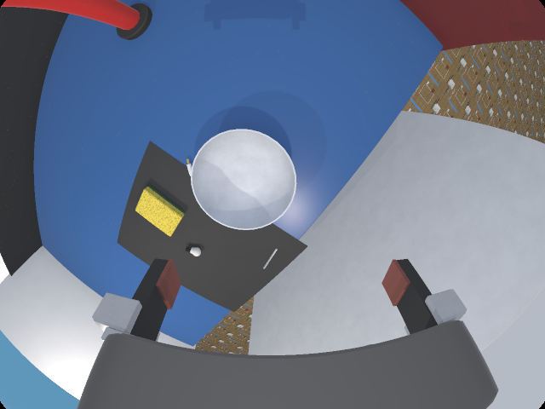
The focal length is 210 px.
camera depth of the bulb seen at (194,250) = 49.2cm
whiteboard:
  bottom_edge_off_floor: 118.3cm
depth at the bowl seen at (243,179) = 42.5cm
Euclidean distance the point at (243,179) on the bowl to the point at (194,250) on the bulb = 22.7cm
